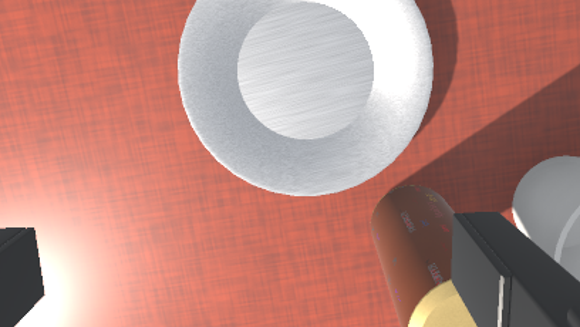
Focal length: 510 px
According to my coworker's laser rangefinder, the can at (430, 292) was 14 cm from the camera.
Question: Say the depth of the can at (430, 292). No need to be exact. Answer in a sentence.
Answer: The camera depth at the can at (430, 292) is 14 cm.

